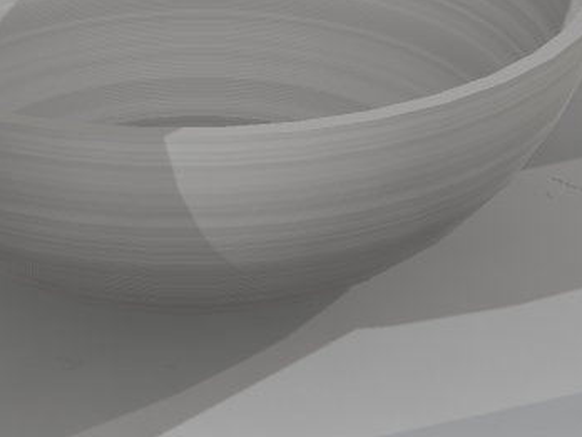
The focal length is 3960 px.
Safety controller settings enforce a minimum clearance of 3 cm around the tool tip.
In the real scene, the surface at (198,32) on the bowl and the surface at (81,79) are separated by 2 cm, point to point.
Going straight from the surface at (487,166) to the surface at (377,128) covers 3 cm.
